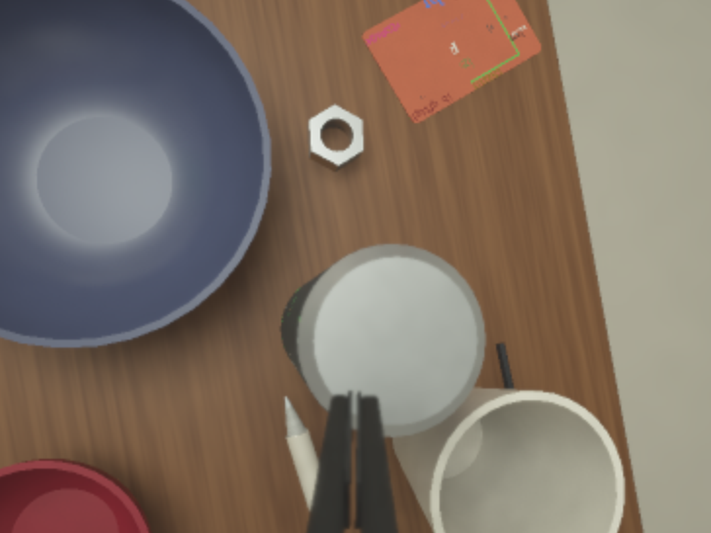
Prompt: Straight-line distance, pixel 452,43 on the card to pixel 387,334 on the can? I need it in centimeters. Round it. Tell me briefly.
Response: Estimated: 21cm.

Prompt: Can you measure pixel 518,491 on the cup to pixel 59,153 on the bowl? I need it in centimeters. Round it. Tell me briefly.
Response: approx 26cm

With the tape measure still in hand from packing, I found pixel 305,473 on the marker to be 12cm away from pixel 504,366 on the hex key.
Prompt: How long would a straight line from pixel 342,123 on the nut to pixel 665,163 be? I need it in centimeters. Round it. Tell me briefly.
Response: Straight line: 109cm.

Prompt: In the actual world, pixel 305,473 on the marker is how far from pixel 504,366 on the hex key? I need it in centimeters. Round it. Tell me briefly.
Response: The answer is 12cm.

